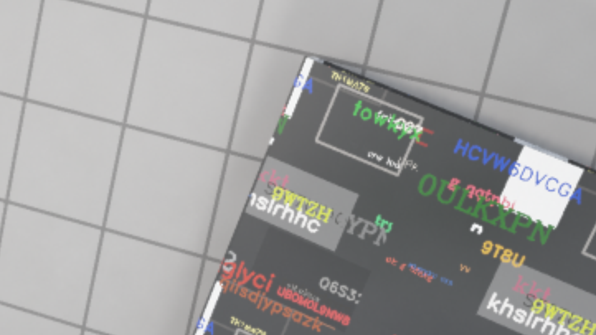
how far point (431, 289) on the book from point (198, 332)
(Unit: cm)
7.3 centimetres

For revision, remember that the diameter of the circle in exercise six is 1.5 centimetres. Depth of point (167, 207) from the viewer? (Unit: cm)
29.5 centimetres

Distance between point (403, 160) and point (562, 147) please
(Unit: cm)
5.5 centimetres

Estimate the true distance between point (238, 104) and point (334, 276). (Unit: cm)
6.7 centimetres

